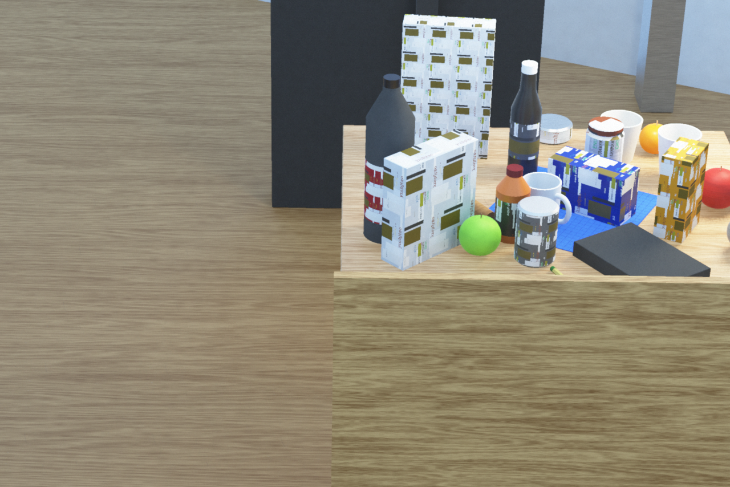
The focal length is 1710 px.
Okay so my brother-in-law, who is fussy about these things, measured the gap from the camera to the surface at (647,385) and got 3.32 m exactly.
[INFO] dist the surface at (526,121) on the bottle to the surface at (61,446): 1.61 m
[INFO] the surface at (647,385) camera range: 3.32 m
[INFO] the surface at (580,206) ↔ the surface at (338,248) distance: 1.9 m
